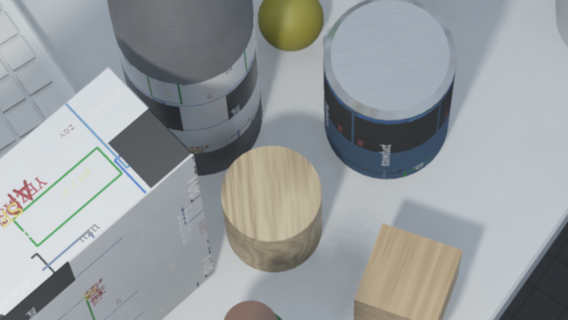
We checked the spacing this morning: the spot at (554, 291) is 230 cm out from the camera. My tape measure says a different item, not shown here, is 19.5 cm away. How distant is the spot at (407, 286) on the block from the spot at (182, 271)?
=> approximately 12.7 cm
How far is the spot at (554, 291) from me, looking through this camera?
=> 230 cm
